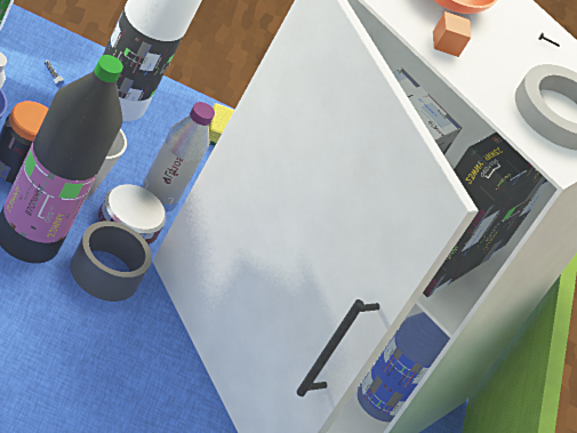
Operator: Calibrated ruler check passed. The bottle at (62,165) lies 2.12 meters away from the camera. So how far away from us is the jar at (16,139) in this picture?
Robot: 2.24 meters
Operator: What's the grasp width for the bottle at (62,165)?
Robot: 0.07 meters
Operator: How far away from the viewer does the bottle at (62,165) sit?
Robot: 2.12 meters
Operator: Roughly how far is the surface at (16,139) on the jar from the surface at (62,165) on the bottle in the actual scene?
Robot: 0.14 meters
